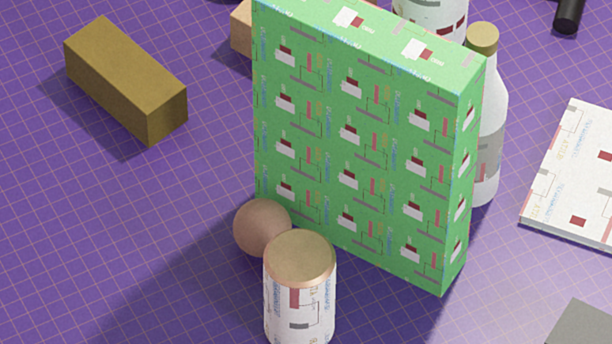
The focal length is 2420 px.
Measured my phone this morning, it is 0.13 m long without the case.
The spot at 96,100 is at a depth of 2.4 m.
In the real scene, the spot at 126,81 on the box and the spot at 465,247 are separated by 0.4 m, point to point.
